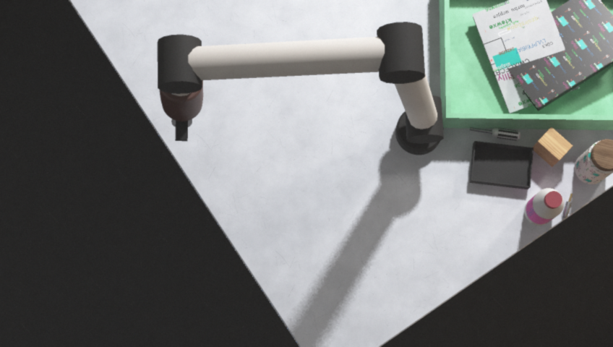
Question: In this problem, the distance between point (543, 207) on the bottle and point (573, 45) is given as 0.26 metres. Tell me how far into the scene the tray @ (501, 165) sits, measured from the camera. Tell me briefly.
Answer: 1.58 metres from the camera.

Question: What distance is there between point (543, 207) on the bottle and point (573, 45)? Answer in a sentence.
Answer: The answer is 0.26 metres.

